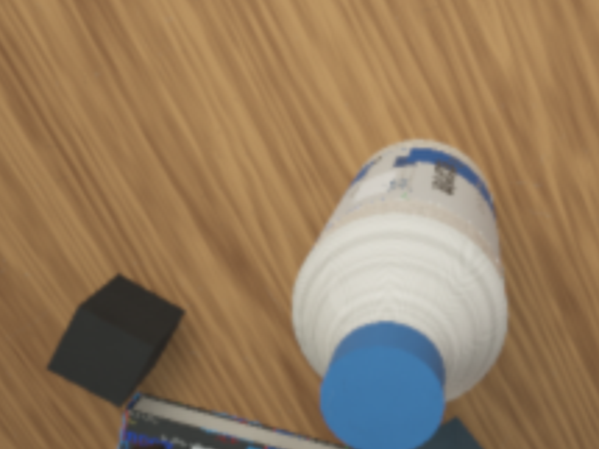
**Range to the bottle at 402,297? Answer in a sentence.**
In camera coordinates, the bottle at 402,297 has a depth of 18 cm.

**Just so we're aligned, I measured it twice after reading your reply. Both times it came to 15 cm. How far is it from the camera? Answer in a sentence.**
The camera is separated from the bottle at 402,297 by 15 cm.

